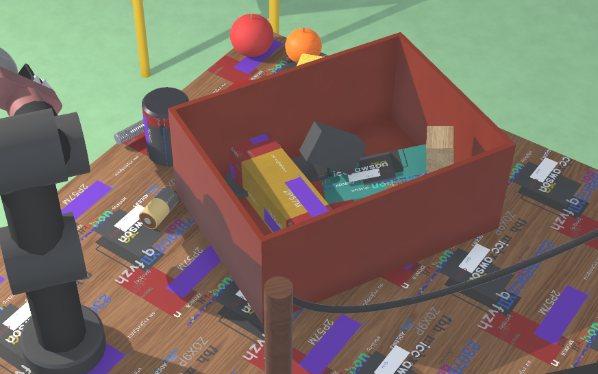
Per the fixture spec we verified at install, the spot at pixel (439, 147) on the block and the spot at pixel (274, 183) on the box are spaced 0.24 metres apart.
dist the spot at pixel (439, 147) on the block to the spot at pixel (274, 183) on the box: 0.24 metres.
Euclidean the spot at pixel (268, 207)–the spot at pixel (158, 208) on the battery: 0.18 metres.
